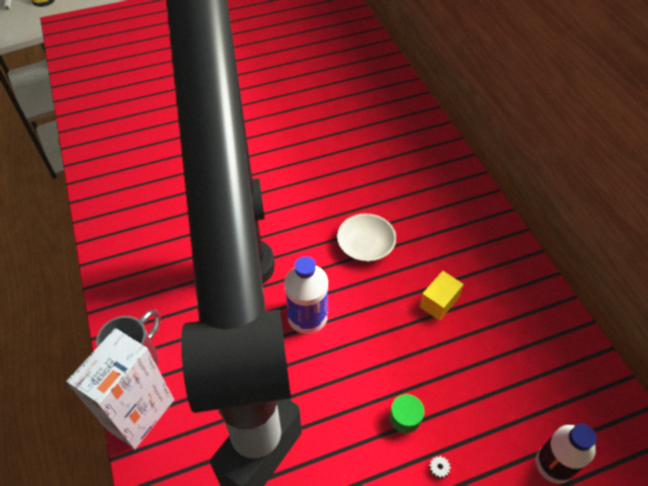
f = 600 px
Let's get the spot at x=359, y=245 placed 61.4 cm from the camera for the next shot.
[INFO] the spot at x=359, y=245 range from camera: 106.6 cm
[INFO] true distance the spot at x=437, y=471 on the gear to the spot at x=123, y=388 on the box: 43.5 cm
